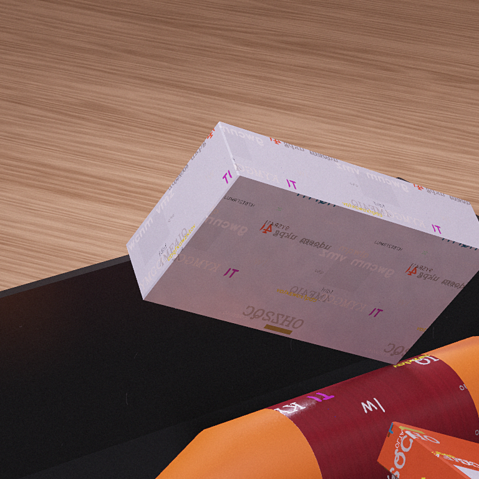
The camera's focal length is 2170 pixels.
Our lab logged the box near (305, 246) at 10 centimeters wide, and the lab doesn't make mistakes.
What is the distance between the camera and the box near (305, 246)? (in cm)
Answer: 110.5 centimeters
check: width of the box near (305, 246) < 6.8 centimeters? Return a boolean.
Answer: false
